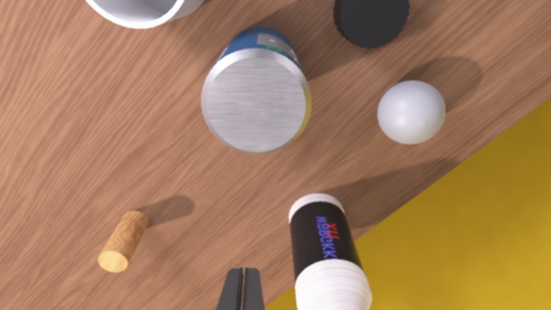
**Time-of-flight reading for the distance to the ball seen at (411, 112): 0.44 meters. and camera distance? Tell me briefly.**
Seen from the camera, the ball seen at (411, 112) lies at a depth of 0.44 meters.

